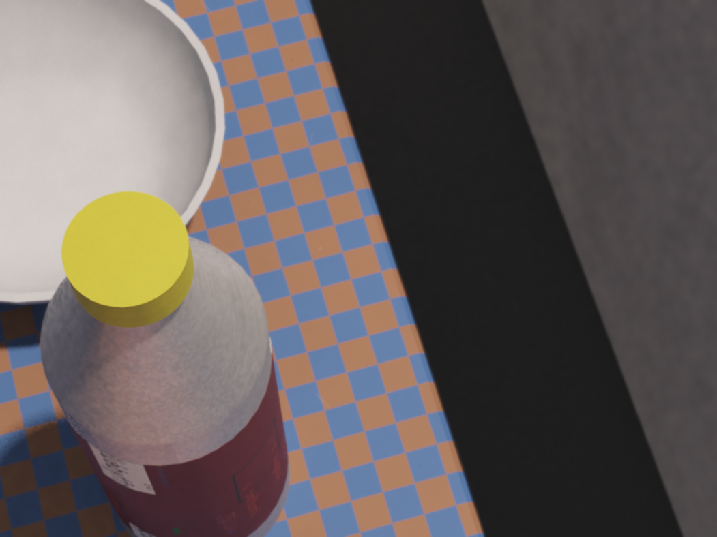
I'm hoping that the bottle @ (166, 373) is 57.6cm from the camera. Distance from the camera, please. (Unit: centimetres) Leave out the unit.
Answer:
41.3
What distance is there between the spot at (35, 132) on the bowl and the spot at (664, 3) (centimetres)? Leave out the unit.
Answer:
42.4
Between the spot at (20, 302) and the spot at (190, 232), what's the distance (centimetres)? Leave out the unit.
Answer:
7.5
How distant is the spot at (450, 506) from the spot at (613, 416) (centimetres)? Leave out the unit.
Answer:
66.5
